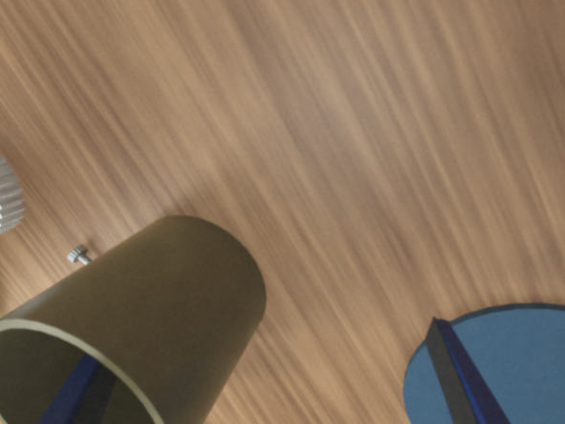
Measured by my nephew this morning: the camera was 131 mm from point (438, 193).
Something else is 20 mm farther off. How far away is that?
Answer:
151 mm.
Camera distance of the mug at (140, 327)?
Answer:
108 mm.
